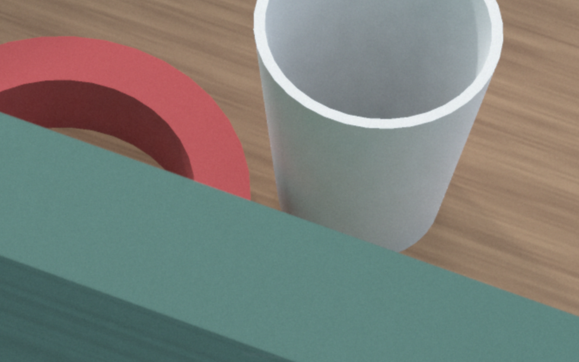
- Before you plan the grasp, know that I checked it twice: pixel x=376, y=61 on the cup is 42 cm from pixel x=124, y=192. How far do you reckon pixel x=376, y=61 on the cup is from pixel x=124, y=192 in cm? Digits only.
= 42
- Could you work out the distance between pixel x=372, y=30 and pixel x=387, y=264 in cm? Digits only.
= 41.6
